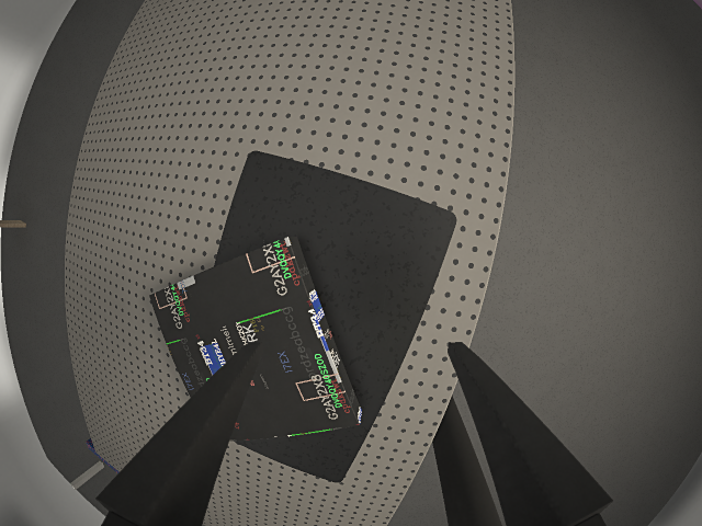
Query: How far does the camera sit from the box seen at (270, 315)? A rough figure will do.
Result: around 23 cm
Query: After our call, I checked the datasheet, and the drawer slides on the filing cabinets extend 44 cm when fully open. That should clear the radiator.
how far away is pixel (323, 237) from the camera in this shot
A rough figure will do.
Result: around 24 cm
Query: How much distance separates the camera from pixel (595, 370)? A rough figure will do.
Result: around 99 cm
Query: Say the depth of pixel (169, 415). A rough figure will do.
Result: around 29 cm
